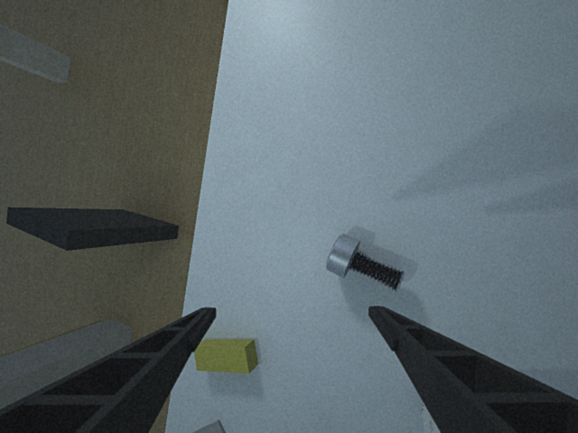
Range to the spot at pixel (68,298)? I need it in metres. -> 2.065 m
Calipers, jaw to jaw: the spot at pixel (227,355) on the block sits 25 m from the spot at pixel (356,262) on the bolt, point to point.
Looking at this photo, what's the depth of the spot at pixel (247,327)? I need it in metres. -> 0.301 m
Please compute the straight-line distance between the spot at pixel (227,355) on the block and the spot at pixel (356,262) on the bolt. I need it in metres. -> That 25 m doesn't fit this picture. I'd estimate 0.19 m.
